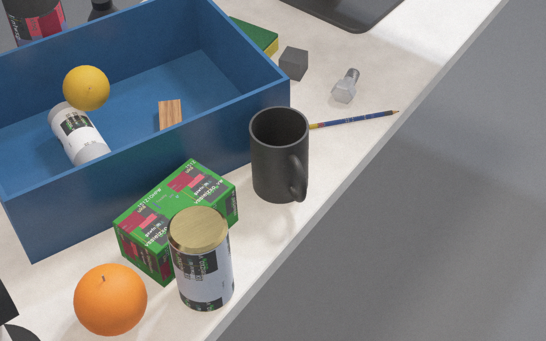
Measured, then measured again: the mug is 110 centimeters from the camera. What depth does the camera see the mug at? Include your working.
Depth ≈ 110.0 cm (as stated)
No estimate is needed, so the answer is 110.0 cm.
